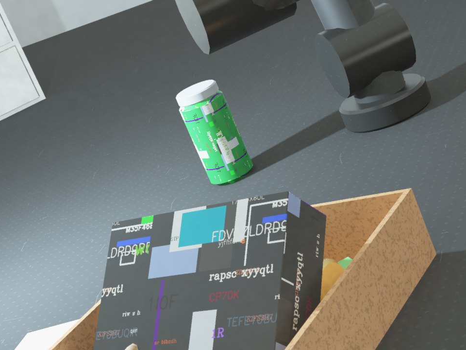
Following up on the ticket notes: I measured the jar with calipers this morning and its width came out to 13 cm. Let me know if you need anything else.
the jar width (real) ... 13 cm
